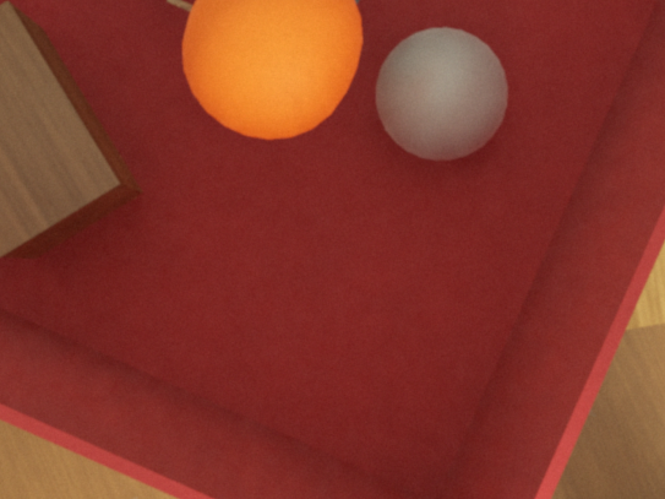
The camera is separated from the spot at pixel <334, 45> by 50.7cm.
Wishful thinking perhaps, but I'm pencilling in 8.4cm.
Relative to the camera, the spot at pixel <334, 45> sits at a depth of 50.7cm.
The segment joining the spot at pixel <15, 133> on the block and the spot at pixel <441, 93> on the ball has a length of 17.4cm.
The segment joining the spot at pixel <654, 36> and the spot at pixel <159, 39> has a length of 21.9cm.
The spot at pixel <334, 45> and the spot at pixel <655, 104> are 12.1cm apart.
